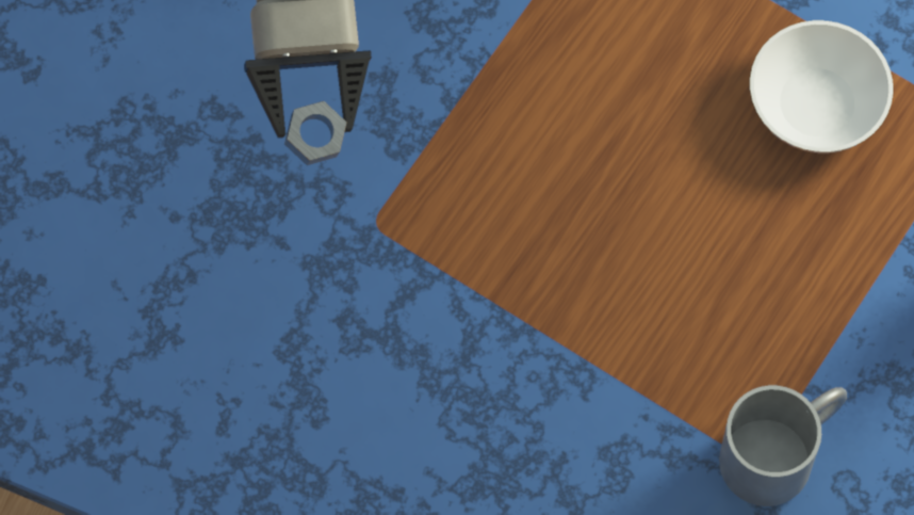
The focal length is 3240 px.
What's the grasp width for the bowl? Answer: 0.11 m.
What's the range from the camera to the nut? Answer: 2.29 m.
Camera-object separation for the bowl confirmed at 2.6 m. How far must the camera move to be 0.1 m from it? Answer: 2.5 m.
